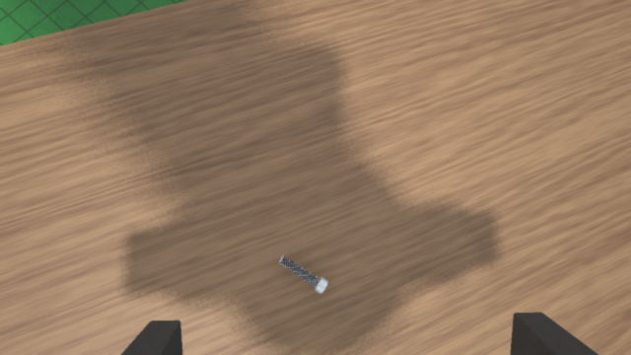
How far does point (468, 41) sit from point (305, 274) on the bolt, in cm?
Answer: 13.7 cm
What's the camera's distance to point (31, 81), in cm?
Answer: 16 cm
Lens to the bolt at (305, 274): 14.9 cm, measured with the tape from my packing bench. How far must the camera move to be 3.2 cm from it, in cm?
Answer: 11.7 cm
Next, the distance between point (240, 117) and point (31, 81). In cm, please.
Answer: 7.7 cm
